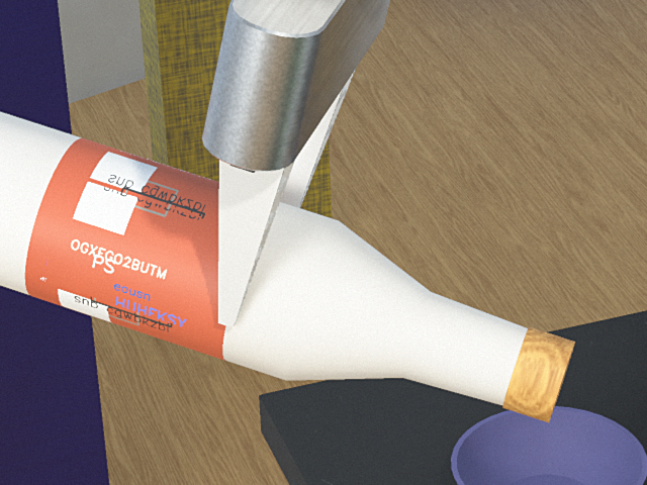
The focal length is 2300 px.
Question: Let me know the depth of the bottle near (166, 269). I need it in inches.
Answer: 31.4 inches.

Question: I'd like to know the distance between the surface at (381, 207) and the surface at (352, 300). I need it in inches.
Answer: 103.6 inches.

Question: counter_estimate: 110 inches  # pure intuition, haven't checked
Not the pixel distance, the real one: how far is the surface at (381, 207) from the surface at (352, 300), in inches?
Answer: 103.6 inches.

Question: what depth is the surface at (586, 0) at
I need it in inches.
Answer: 158.4 inches.

